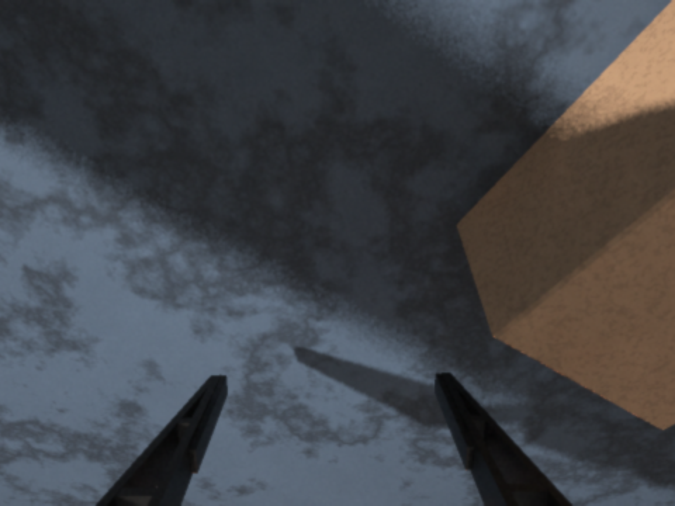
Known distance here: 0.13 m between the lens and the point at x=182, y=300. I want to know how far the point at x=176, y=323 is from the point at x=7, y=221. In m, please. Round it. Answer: about 0.05 m
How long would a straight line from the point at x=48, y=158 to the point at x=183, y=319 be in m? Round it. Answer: about 0.05 m
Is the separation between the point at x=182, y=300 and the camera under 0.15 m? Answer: yes
